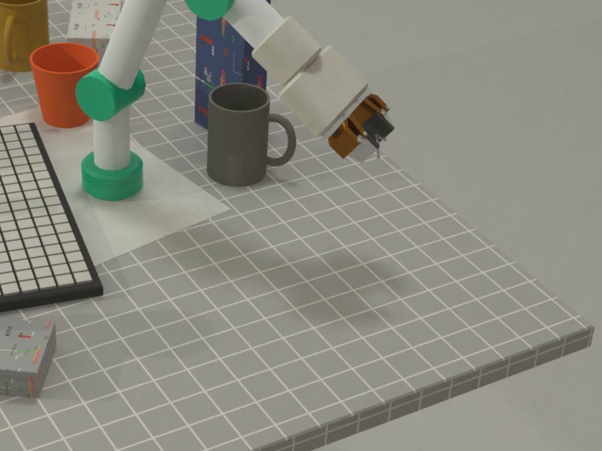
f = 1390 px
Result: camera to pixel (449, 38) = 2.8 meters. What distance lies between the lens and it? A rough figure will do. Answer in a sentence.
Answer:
The range from the camera to pixel (449, 38) is 2.8 meters.
